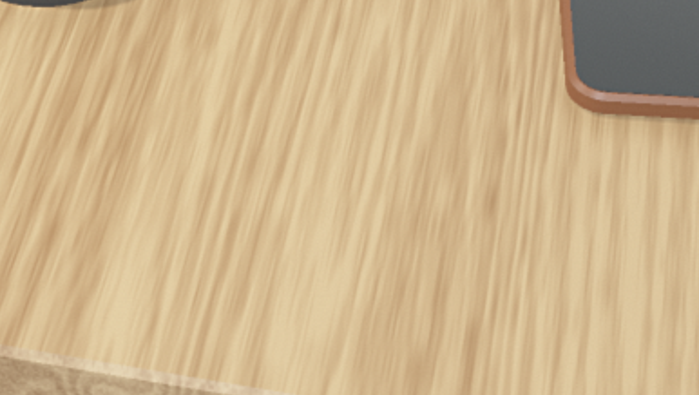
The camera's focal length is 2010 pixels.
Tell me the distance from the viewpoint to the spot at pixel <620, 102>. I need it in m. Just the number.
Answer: 0.563
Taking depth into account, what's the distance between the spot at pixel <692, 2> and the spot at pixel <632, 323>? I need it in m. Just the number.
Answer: 0.119
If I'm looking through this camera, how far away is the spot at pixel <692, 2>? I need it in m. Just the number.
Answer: 0.591
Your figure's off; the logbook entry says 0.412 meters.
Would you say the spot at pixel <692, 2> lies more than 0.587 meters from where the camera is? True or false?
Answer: False.
